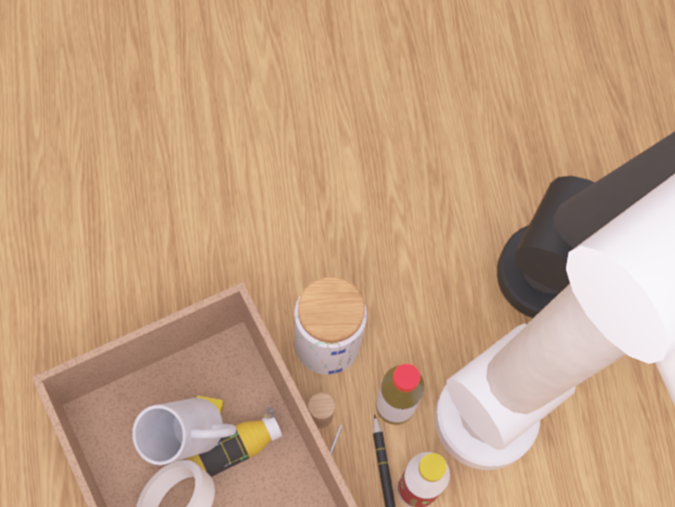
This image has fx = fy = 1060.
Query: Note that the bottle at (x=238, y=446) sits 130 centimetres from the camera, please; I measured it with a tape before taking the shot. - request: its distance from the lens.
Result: 130 centimetres.
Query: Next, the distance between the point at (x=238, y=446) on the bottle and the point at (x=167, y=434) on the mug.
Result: 8.8 centimetres.
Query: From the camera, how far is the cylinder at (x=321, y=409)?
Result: 131.4 centimetres.
